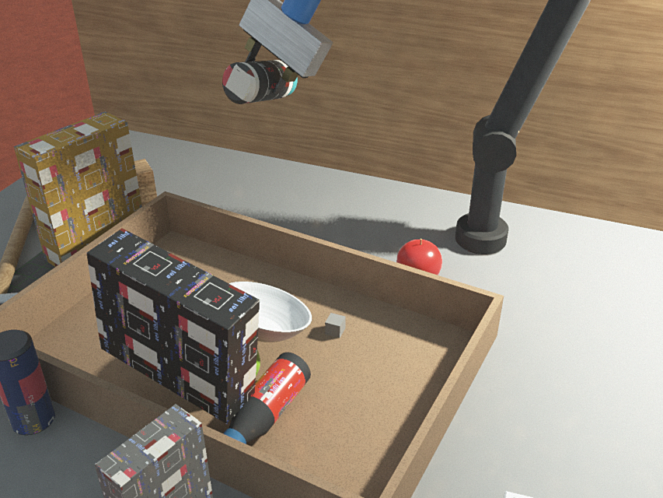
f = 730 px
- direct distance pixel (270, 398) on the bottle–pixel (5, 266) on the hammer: 537 mm
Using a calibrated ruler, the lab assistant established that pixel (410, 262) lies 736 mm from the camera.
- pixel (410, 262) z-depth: 736 mm
